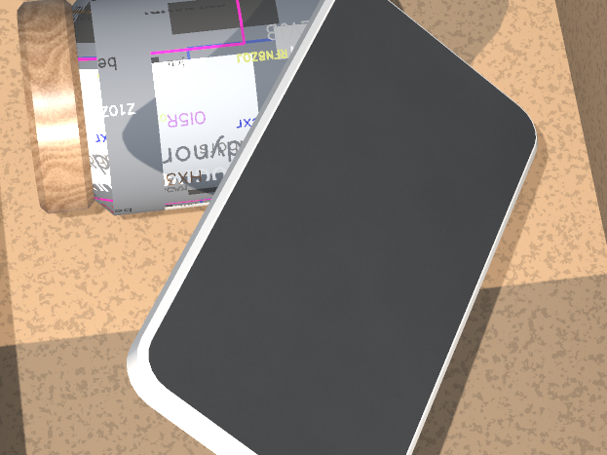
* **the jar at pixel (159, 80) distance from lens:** 57.3 centimeters
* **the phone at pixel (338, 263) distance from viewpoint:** 52.5 centimeters
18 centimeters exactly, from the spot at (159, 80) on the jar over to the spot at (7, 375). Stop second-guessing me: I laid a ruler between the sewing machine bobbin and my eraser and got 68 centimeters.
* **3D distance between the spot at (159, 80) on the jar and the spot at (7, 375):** 18 centimeters
